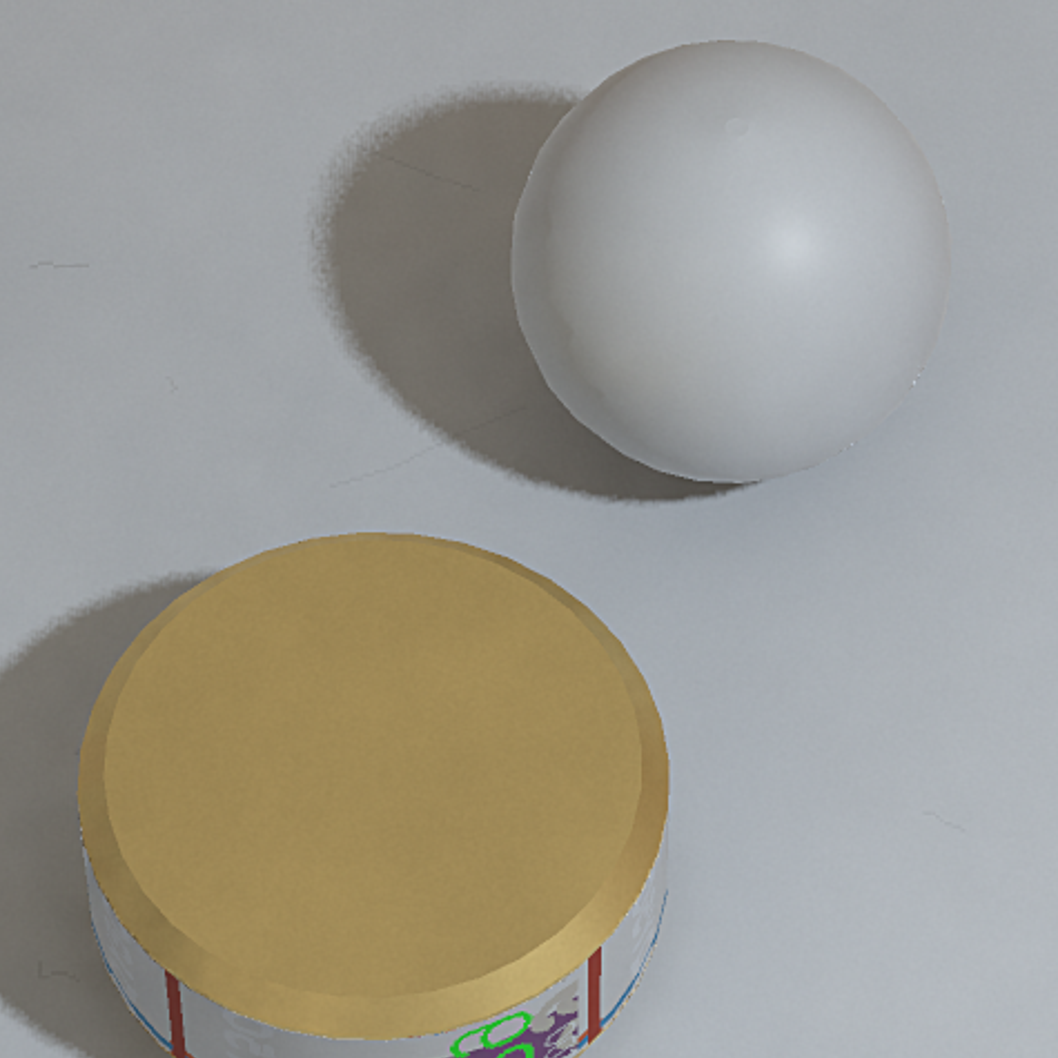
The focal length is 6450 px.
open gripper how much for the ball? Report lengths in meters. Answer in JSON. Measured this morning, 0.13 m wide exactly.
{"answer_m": 0.13}
